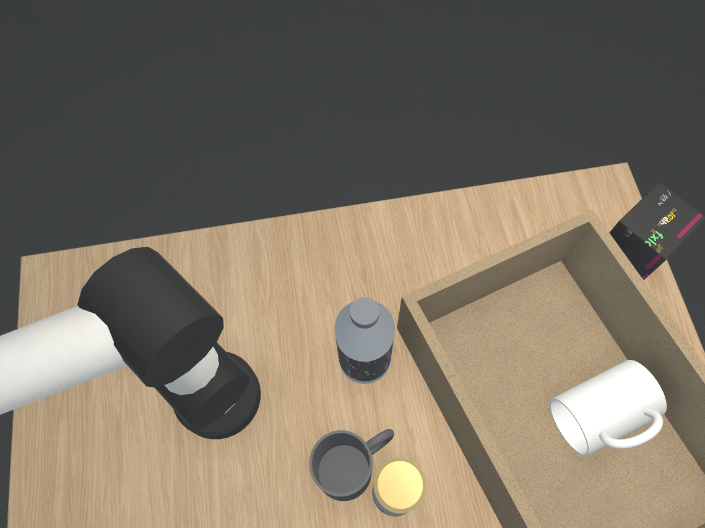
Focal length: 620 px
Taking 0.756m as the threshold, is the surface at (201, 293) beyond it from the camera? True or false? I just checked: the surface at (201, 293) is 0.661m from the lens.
false
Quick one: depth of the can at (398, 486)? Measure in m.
The depth is 0.48m.
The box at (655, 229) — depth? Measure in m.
The camera is 0.572m from the box at (655, 229).
